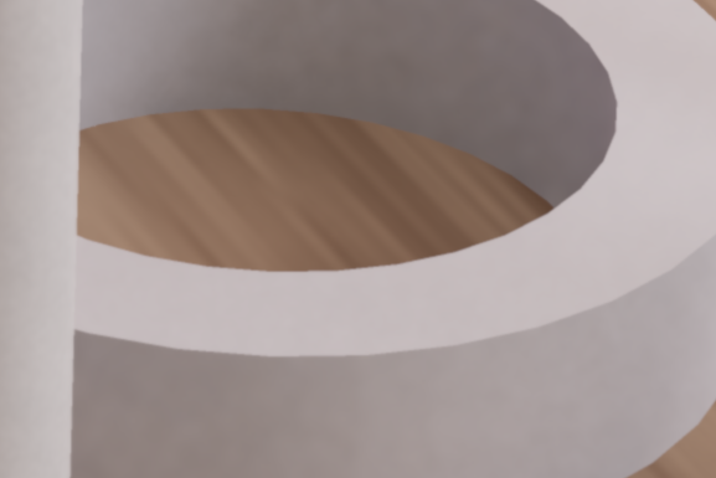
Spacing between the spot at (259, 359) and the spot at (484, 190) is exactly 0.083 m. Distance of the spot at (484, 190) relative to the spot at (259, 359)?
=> 0.083 m
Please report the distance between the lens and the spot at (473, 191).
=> 0.577 m
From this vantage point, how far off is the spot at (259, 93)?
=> 0.59 m
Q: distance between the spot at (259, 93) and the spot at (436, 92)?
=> 0.022 m
